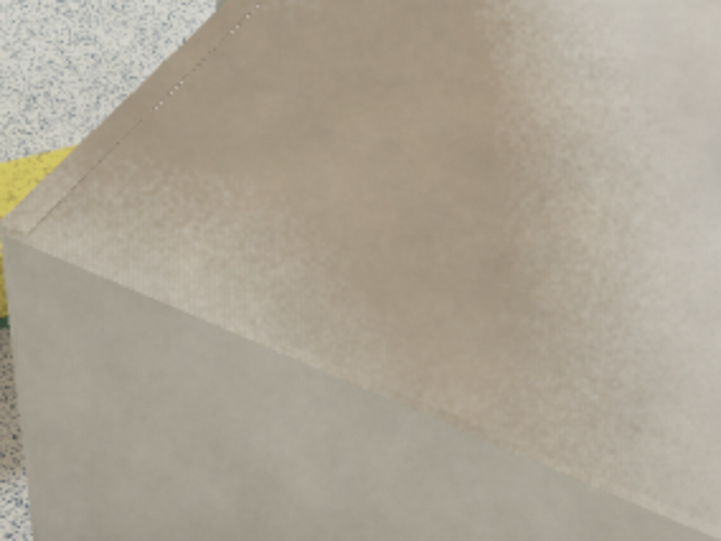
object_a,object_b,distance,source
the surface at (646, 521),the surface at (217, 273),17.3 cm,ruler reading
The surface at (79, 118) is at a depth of 102.3 cm.
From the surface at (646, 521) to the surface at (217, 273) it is 17.3 cm.
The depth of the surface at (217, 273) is 66.9 cm.
